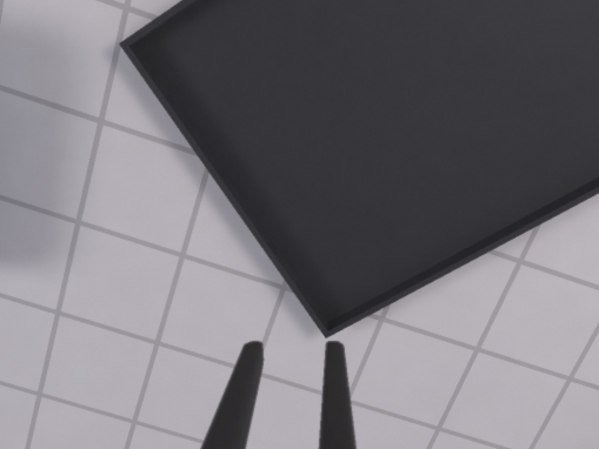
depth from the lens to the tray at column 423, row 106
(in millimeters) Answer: around 286 millimeters
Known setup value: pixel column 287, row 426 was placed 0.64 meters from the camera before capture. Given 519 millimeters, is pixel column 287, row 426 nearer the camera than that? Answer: no
